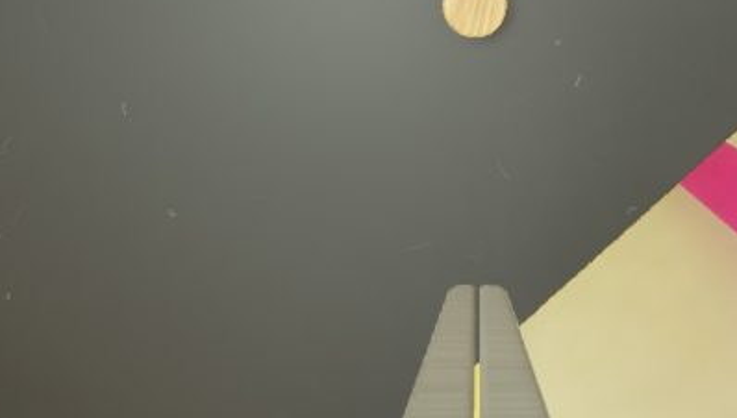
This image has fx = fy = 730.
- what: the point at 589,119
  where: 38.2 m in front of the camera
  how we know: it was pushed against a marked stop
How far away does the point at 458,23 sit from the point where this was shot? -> 35.7 centimetres
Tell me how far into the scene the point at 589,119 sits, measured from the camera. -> It looks closer to 38.2 centimetres, so I'd double-check that 38.2 m.
